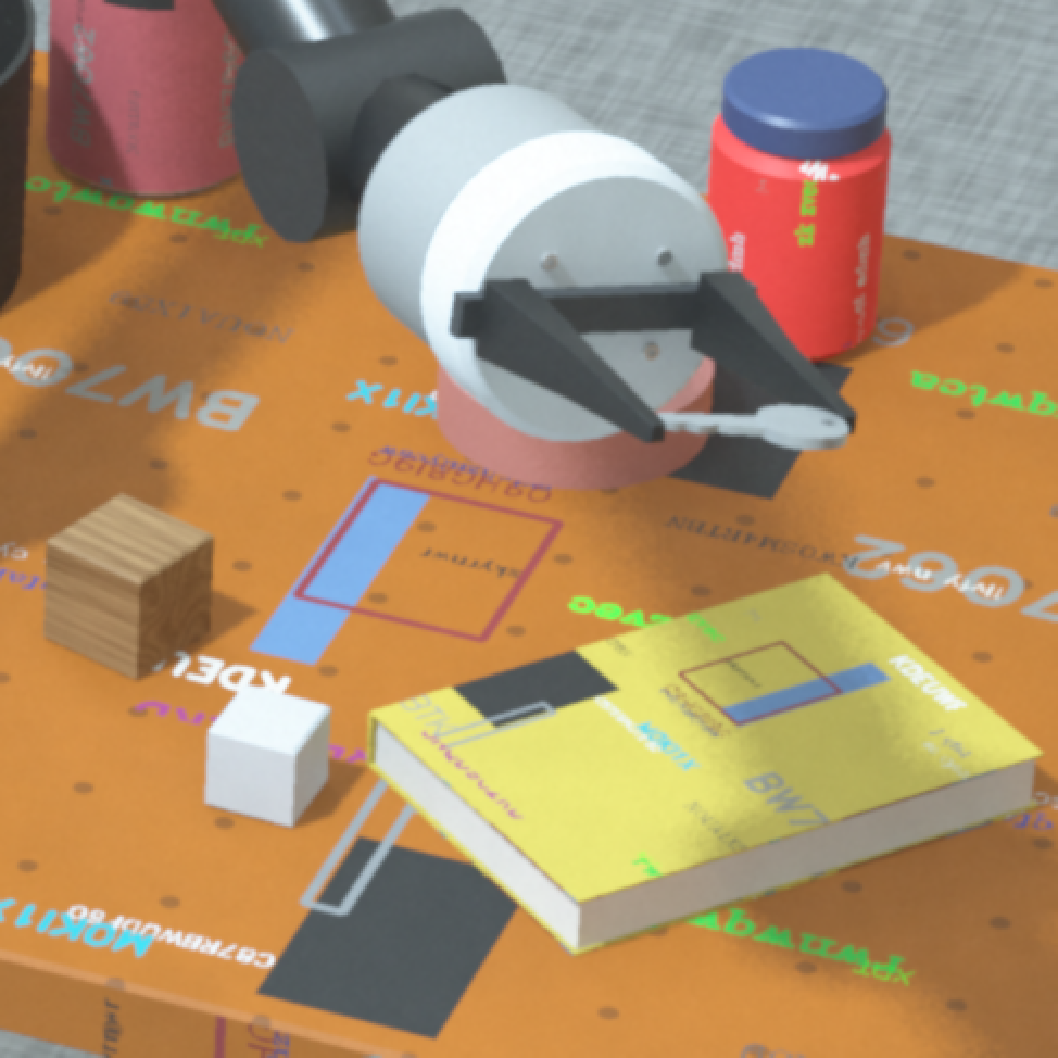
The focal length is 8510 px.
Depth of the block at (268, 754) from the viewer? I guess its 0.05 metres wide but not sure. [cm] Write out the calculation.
Actual size ≈ 3.9 cm
Opposite edges: (209, 740), (327, 771)
Size in pixels = sqrt((327 - 209)^2 + (771 - 740)^2) = 122 px
Distance = focal length * actual size / size in pixels = 8510 * 3.9 / 122 = 272.0 cm
